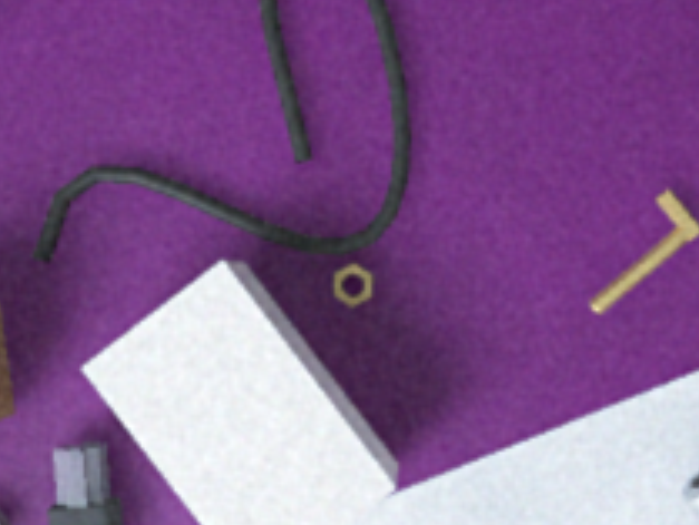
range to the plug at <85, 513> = 242 millimeters
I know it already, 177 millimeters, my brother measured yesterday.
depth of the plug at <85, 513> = 177 millimeters
